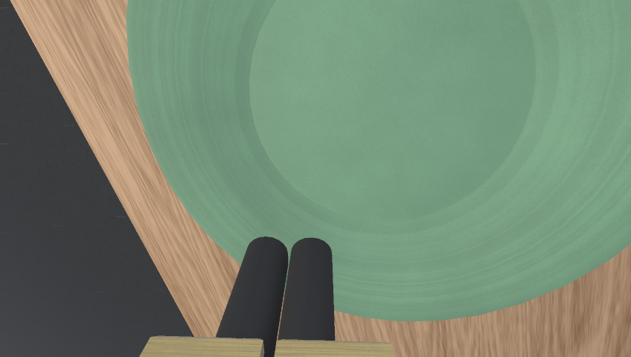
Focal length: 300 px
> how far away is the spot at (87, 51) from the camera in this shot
148 millimetres
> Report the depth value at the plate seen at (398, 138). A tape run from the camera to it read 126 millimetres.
126 millimetres
